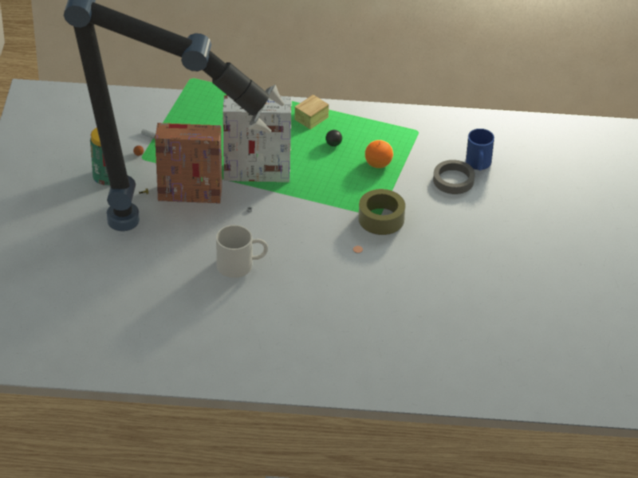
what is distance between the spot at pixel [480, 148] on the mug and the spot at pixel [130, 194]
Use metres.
0.87 m

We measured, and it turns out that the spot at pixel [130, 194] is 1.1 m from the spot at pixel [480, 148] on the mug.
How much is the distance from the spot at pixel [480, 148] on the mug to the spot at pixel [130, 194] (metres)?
1.1 m

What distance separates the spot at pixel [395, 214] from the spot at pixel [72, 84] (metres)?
1.23 m

